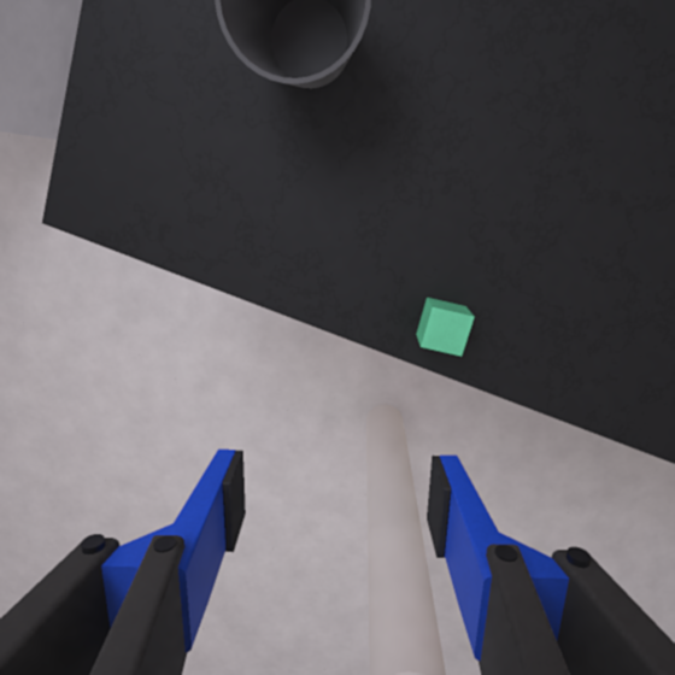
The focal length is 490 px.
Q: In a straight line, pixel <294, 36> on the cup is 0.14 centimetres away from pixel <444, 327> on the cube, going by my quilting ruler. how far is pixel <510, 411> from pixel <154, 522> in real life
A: about 97.7 centimetres
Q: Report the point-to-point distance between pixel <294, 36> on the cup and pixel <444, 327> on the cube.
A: About 24.9 centimetres, going by the photo. Is 0.14 centimetres a typo?
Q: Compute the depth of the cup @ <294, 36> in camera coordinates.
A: about 36.4 centimetres
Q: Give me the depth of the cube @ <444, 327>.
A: about 39.4 centimetres
